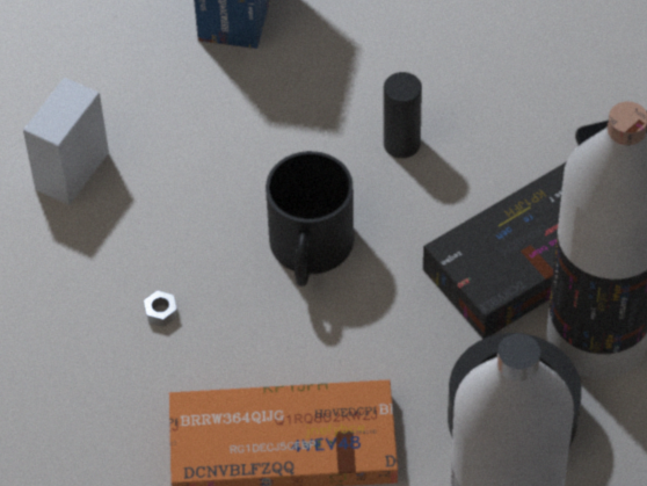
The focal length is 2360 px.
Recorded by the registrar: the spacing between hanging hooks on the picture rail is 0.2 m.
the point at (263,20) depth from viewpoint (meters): 2.25
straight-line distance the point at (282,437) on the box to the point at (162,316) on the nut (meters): 0.17
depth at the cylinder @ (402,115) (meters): 2.11
